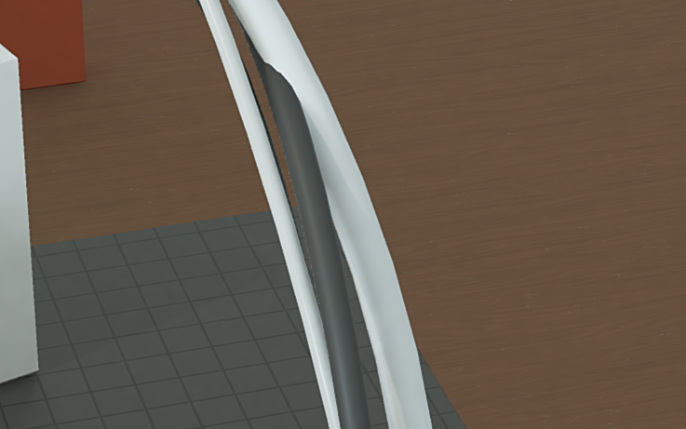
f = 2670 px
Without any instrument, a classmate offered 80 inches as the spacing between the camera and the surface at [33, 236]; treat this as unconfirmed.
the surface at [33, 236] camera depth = 104.5 inches
